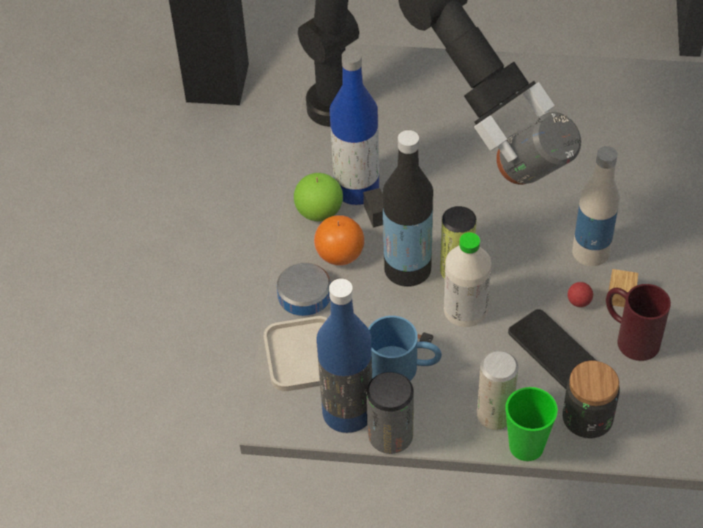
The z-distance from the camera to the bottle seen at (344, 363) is 6.3 feet.
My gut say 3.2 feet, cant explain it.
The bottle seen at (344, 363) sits 6.3 feet from the camera.
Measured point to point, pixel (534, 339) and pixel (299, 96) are 5.3 feet apart.
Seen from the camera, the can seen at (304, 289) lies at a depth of 7.2 feet.
